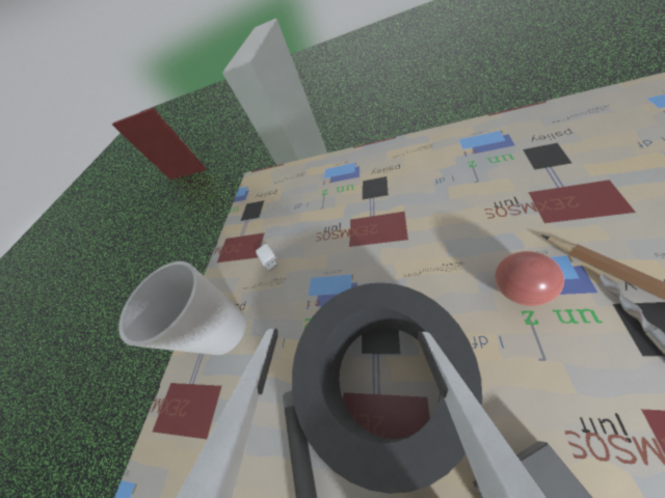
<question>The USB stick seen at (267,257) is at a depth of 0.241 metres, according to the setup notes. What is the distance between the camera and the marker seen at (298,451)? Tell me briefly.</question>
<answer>0.143 metres from the camera.</answer>
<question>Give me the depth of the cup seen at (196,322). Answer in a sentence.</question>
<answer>That's 0.161 metres.</answer>
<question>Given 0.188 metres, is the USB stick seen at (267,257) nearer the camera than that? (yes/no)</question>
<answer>no</answer>
